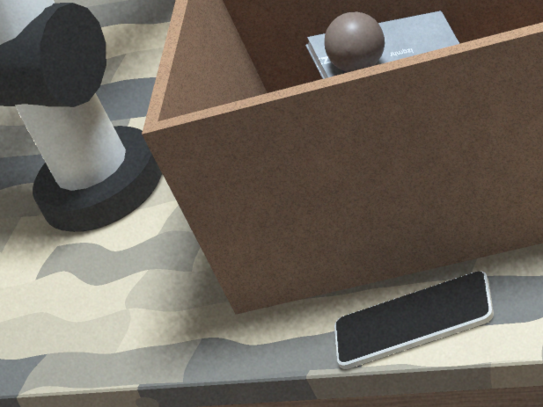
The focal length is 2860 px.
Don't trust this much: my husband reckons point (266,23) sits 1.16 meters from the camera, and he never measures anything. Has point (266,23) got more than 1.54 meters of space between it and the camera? yes
